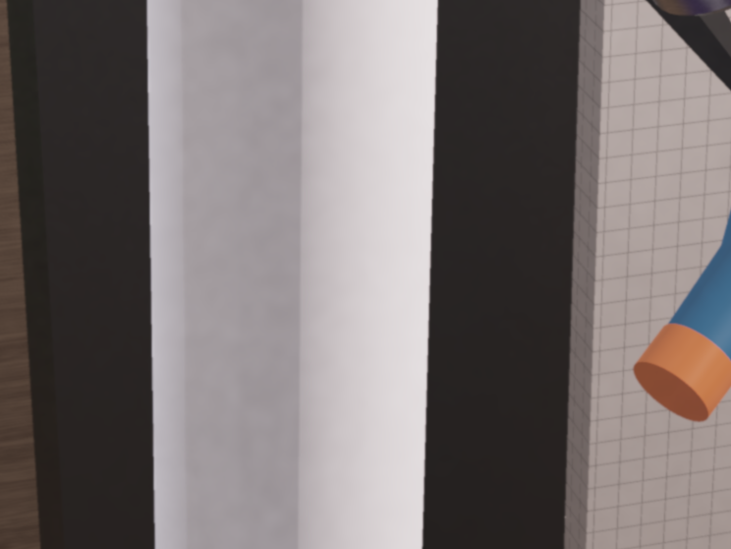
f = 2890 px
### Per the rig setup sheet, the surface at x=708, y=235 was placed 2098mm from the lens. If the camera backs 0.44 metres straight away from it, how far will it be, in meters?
2.538

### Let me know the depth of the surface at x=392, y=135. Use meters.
0.683

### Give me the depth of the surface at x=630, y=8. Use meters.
2.003

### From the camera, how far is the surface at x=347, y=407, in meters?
0.703

